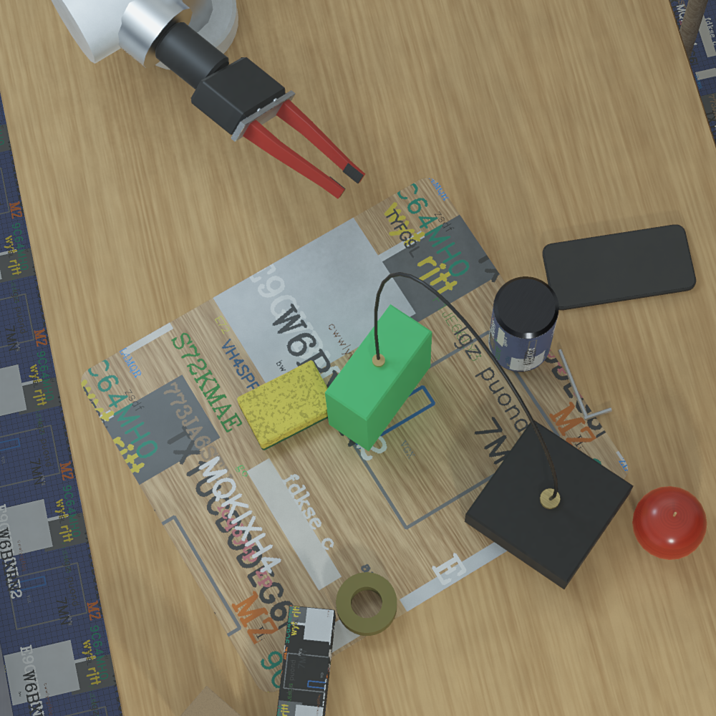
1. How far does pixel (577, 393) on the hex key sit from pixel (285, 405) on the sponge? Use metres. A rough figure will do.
0.3 metres
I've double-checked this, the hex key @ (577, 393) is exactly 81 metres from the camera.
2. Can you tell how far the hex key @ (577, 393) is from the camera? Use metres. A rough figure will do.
Roughly 2 metres. The 81 metres figure must have the wrong number or unit.
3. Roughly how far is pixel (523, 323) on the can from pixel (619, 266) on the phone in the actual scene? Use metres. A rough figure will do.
0.2 metres
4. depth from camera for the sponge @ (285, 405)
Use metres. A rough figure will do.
2 metres
